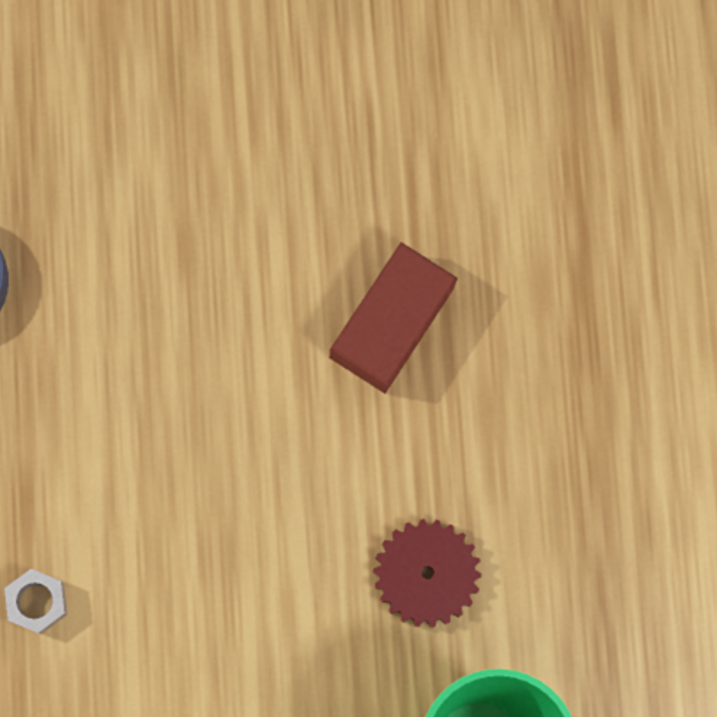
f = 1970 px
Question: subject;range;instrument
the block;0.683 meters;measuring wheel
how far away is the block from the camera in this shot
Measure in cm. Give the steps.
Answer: Depth = 68.3 cm (your figure)
So the depth is 68.3 cm.
